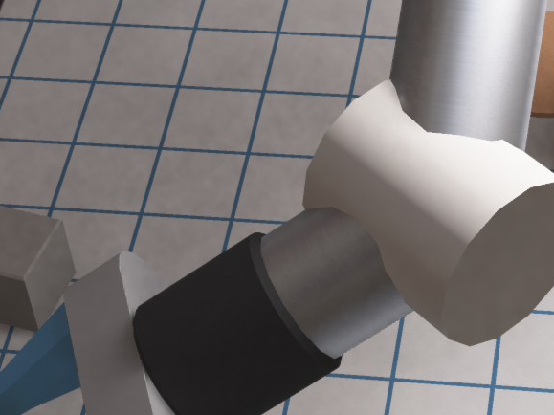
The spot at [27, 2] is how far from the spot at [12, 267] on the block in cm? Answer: 28 centimetres
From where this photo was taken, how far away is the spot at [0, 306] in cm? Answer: Depth: 109 centimetres.
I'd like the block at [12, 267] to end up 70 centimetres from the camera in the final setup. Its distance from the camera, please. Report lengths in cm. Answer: Estimated at 107 centimetres.
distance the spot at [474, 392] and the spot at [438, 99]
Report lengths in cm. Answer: Roughly 30 centimetres in a straight line.
